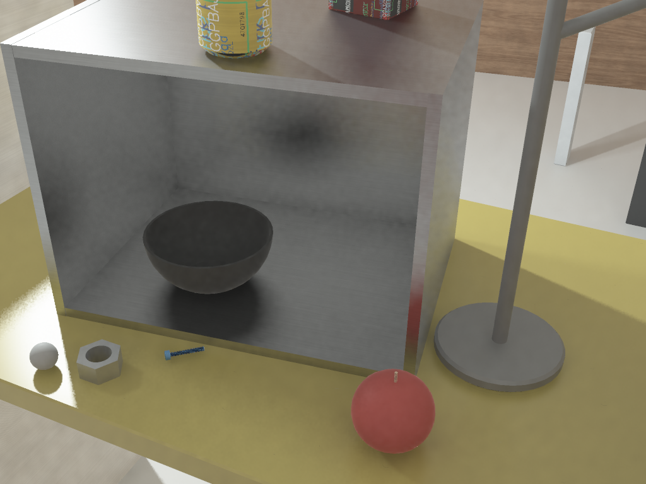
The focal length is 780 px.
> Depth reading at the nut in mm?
746 mm
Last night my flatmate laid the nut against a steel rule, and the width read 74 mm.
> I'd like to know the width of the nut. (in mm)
74 mm
